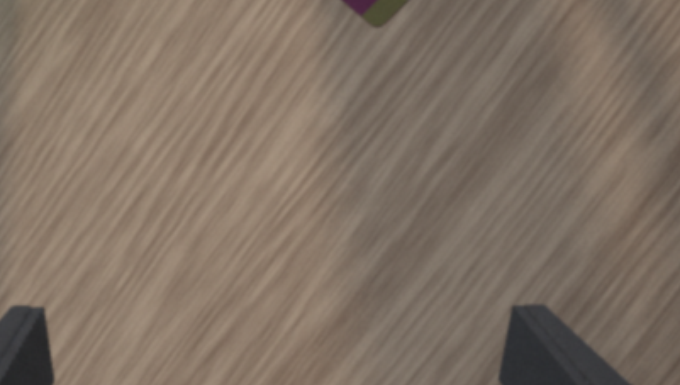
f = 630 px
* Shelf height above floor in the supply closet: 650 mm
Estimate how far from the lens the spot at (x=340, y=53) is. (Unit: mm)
214 mm.
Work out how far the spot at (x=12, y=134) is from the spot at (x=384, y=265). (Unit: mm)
149 mm.
